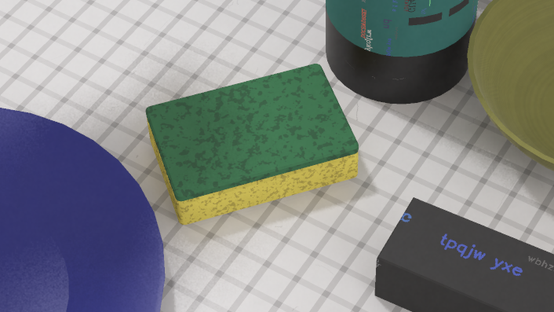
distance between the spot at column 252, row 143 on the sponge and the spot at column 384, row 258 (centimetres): 10.6
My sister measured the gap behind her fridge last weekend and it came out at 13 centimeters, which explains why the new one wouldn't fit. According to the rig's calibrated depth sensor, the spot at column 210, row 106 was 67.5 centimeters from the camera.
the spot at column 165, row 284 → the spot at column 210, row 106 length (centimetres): 9.7
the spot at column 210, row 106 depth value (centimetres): 67.5
